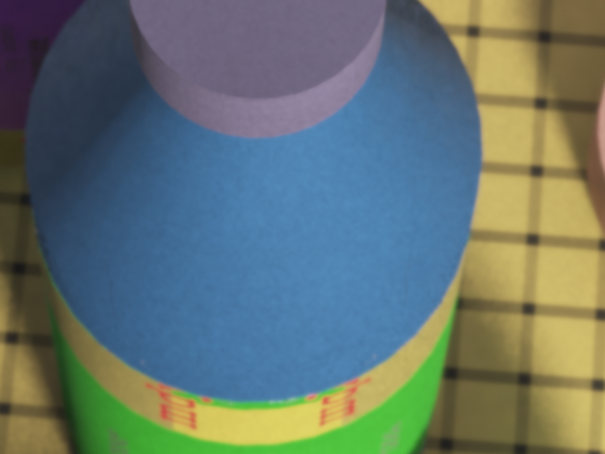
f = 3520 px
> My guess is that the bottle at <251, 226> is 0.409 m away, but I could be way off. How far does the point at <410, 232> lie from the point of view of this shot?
about 0.443 m
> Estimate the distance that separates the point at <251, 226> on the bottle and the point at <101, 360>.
about 0.053 m
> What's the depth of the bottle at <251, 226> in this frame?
about 0.429 m
